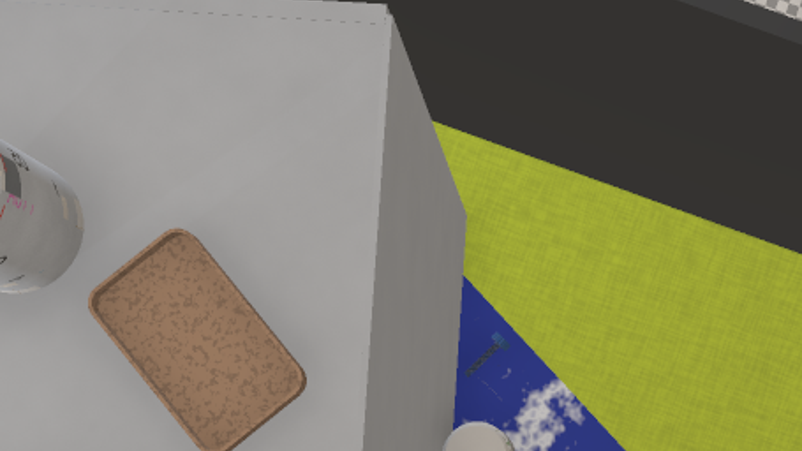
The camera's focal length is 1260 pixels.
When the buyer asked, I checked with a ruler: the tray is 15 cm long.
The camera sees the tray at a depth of 89.8 cm.
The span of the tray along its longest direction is 15 cm.
